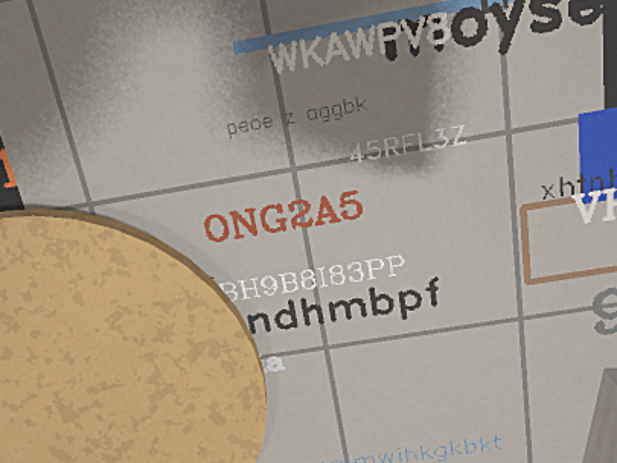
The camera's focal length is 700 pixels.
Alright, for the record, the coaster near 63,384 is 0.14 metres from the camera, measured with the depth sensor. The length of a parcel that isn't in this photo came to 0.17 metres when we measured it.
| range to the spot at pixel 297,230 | 0.132 metres. |
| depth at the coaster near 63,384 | 0.14 metres. |
